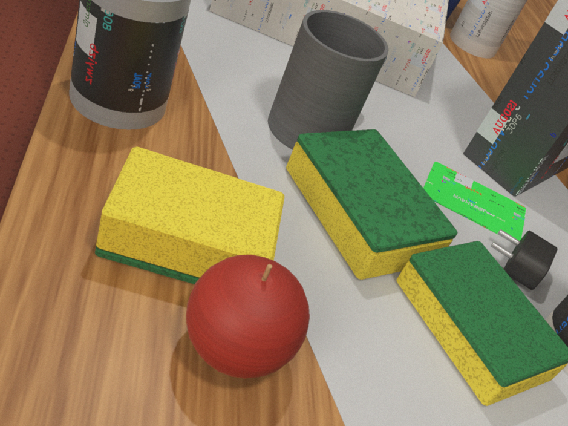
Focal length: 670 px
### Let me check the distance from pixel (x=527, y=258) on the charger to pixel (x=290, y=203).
around 17.2 centimeters

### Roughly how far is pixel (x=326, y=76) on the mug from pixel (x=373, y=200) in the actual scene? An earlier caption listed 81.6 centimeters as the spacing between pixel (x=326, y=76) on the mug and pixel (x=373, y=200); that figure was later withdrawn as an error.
around 9.5 centimeters

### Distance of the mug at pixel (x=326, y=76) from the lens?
around 47.1 centimeters

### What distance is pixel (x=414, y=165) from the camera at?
around 55.3 centimeters

